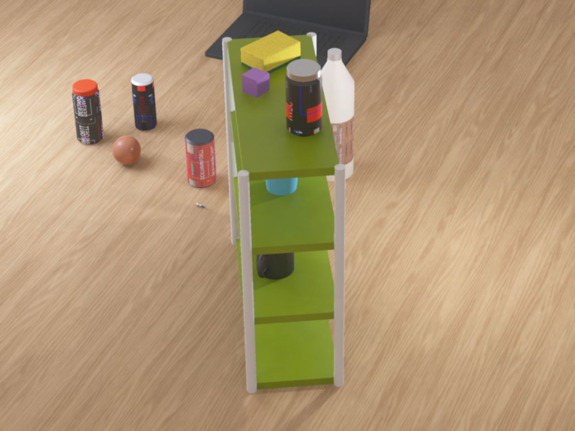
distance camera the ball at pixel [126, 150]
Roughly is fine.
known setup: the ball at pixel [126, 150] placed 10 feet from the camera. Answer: 10 feet.
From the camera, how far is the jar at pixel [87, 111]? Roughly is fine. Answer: 10 feet.
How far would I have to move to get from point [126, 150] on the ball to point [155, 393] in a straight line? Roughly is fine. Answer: 2 feet.
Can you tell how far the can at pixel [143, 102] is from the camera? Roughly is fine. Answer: 10 feet.
